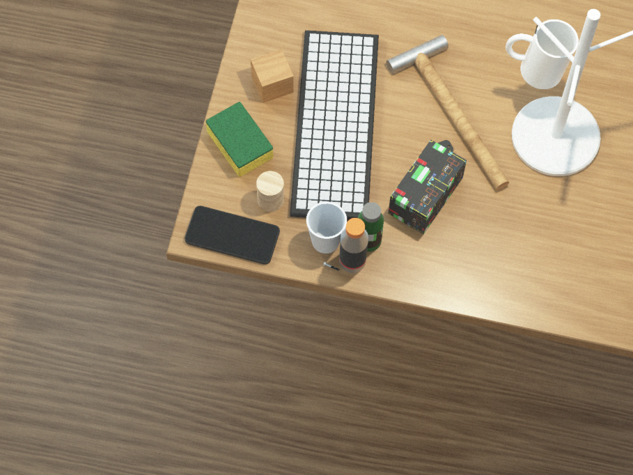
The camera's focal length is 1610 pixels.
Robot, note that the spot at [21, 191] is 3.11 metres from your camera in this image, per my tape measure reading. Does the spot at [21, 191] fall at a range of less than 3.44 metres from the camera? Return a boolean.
true
